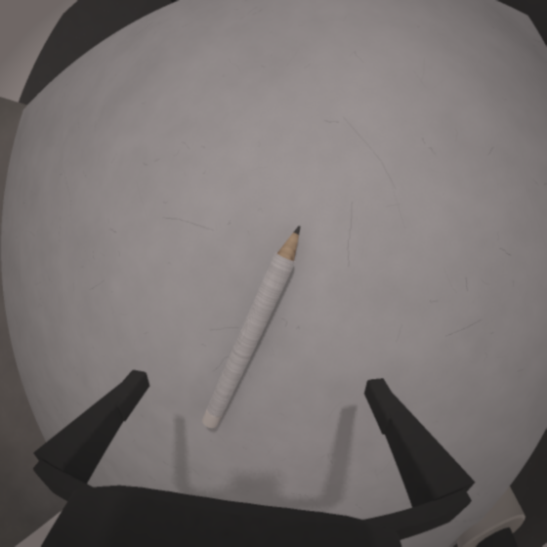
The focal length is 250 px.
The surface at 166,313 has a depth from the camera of 16.1 centimetres.
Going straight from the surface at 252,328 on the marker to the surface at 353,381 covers 6.7 centimetres.
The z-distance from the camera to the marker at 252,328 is 13.4 centimetres.
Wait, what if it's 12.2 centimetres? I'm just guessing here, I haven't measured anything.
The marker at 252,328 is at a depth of 13.4 centimetres.
